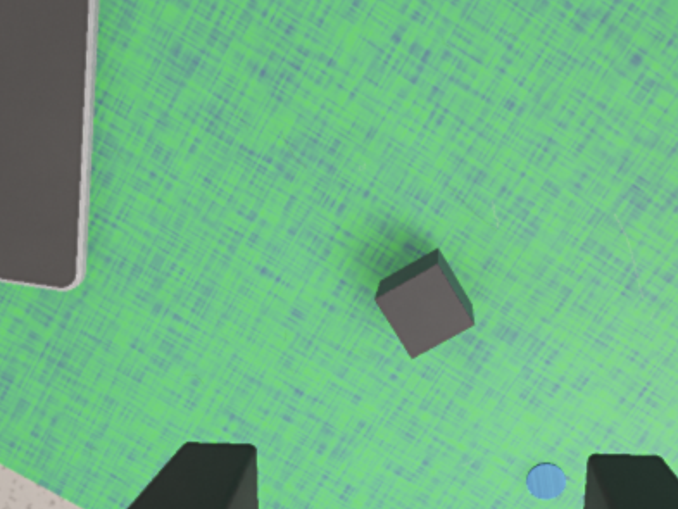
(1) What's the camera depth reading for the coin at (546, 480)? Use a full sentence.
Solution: Relative to the camera, the coin at (546, 480) sits at a depth of 41.3 centimetres.
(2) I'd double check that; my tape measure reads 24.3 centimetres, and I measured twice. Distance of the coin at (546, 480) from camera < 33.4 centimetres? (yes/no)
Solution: Yes.
